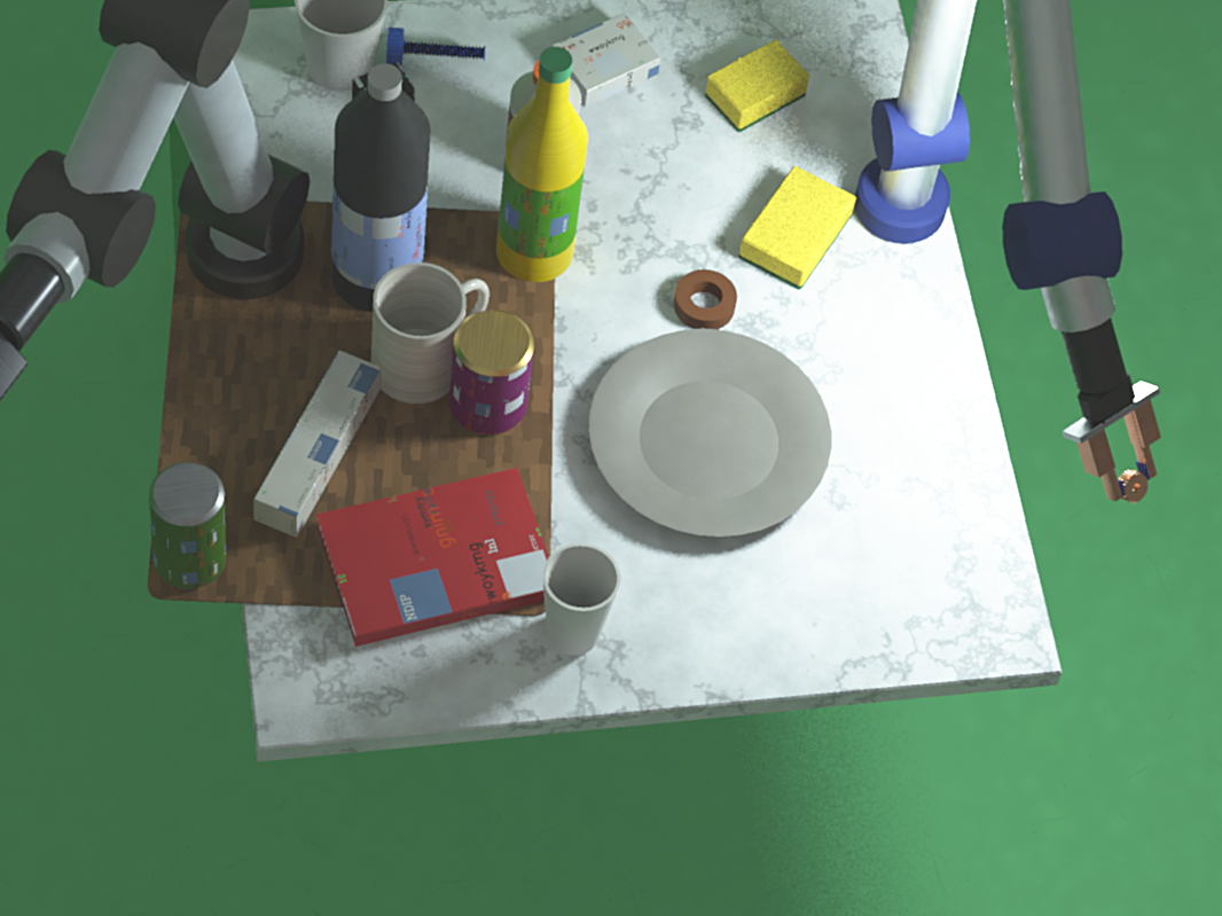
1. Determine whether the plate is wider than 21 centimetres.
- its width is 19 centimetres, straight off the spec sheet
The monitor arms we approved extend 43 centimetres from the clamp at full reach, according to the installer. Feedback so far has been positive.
No
